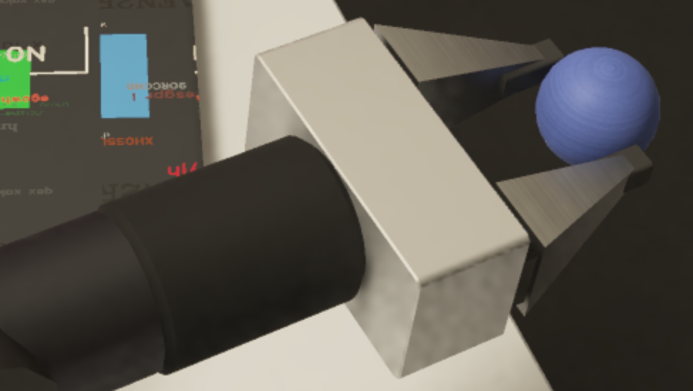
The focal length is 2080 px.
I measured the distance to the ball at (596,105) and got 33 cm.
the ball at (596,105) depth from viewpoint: 33 cm.
